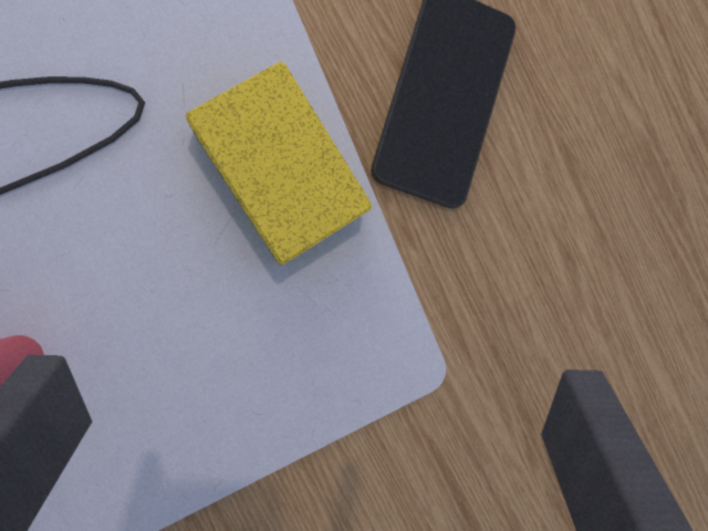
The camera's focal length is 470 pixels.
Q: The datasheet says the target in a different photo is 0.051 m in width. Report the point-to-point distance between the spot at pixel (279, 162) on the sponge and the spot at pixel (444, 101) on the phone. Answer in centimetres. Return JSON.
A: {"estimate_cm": 13.5}
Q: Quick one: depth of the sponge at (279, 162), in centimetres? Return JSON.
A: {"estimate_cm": 29.5}
